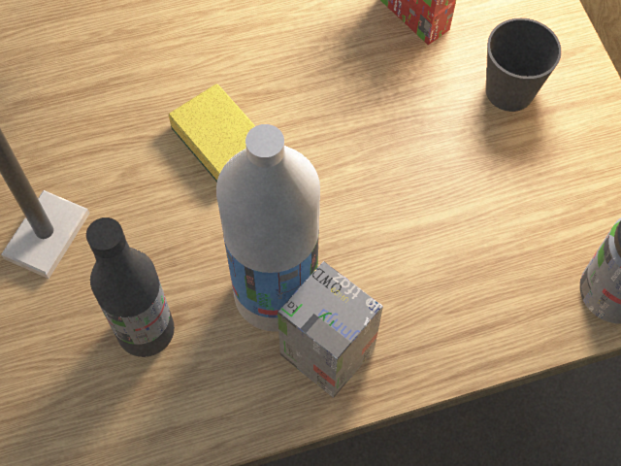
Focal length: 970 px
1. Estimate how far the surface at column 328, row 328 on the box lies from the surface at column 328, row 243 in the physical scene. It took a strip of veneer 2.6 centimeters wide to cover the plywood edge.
Around 19 centimeters.
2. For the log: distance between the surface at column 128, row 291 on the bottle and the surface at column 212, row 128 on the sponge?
My estimate is 28 centimeters.
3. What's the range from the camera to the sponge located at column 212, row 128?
It's 109 centimeters away.
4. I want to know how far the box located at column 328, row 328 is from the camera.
Close to 88 centimeters.
